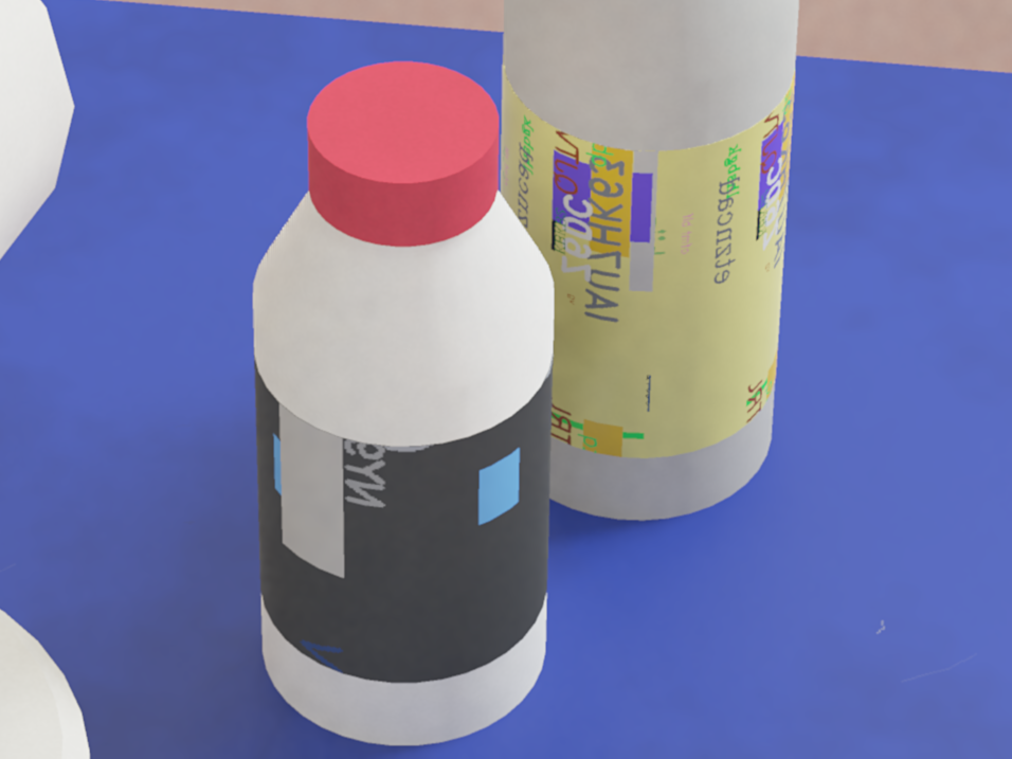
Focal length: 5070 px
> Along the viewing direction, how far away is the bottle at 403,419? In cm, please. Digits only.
80.2
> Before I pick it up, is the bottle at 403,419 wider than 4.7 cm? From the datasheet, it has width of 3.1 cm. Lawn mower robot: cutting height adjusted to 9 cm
no
